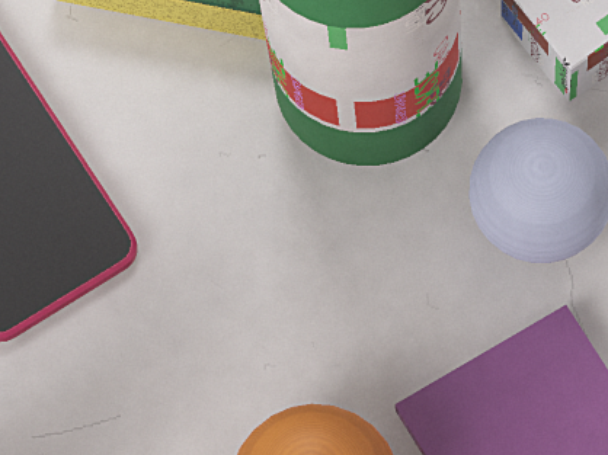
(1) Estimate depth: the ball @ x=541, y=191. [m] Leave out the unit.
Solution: 1.33
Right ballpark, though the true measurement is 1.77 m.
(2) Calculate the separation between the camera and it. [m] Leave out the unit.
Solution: 1.77
